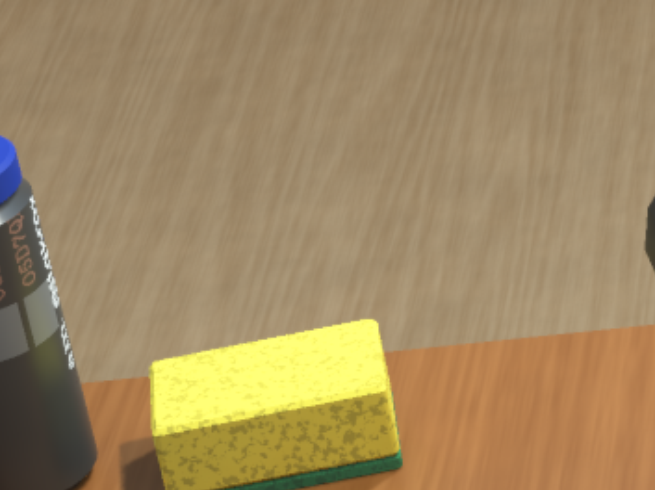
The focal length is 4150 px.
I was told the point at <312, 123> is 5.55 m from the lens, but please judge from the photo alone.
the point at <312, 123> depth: 3.7 m
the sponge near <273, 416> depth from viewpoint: 1.61 m
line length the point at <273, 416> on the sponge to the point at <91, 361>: 1.77 m
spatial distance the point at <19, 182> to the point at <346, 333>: 0.15 m
